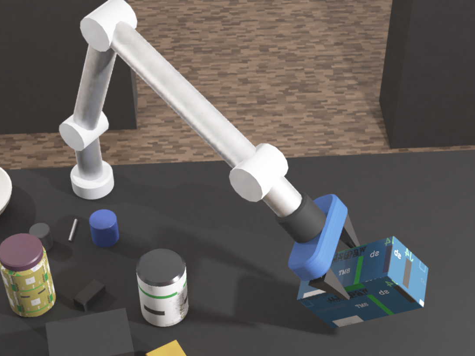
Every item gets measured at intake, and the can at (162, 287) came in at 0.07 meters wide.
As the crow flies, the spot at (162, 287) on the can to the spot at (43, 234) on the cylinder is 0.27 meters.
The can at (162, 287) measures 0.07 meters across.
